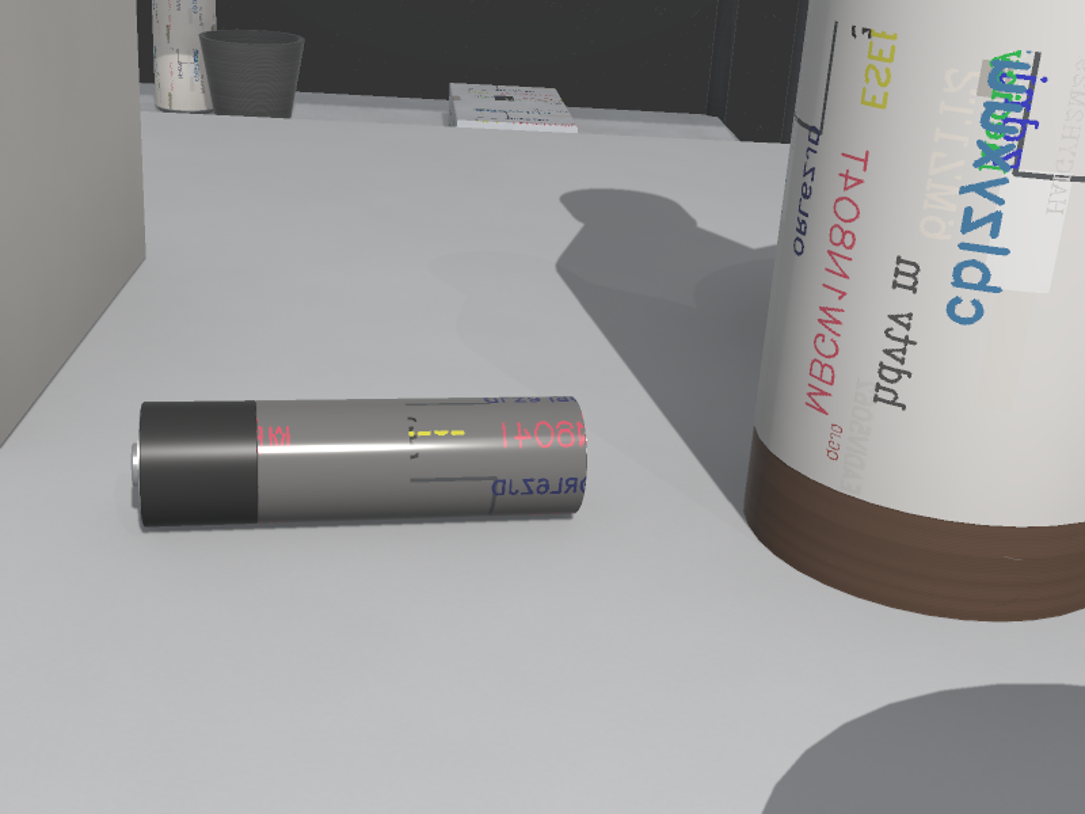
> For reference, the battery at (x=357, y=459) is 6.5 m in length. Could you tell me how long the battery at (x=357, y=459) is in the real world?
About 6.5cm, going by the photo. Is 6.5 m a typo?
